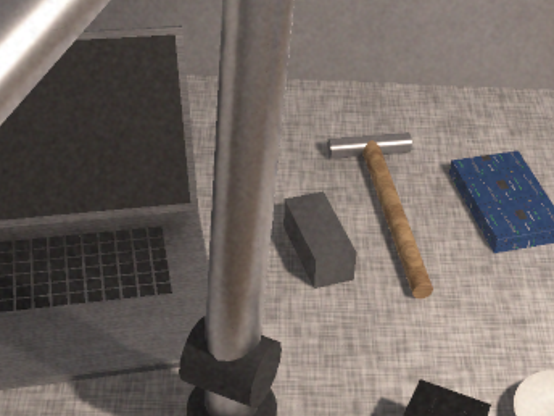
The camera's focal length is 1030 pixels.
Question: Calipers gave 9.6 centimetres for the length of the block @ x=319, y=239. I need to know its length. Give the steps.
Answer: Actual span = 9.6 cm (as stated)
Answer: 9.6 cm
